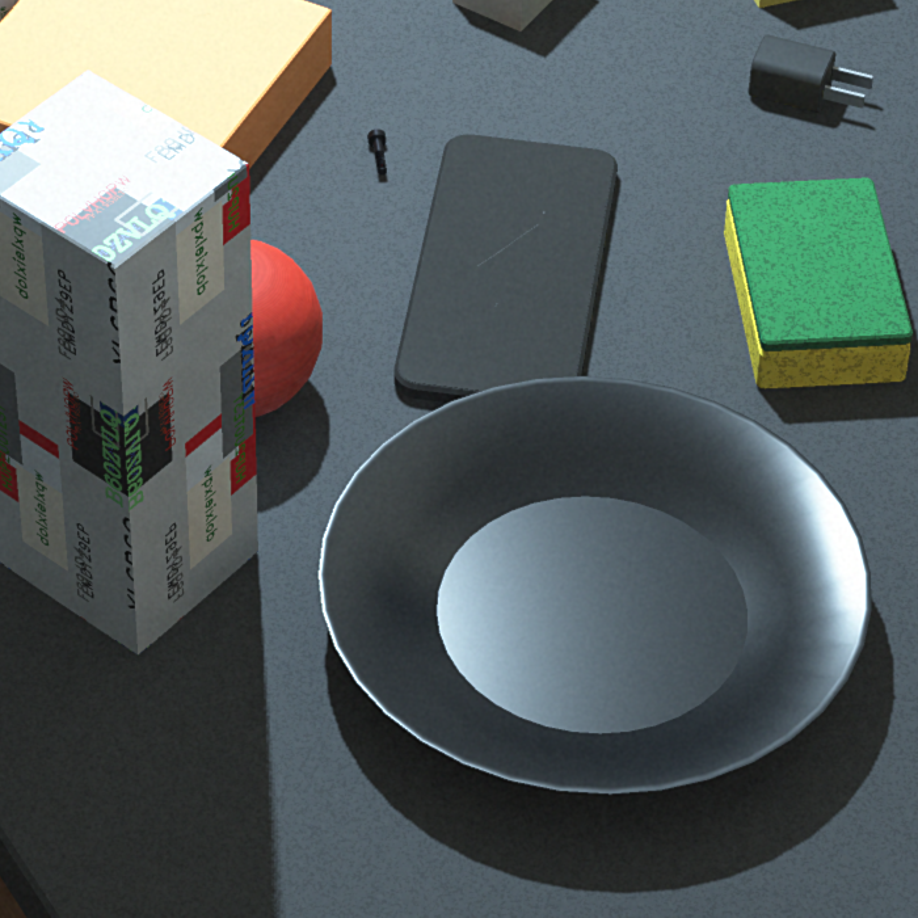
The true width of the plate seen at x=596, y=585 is 0.6 feet.
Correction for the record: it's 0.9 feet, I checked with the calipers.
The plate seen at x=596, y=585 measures 0.9 feet across.
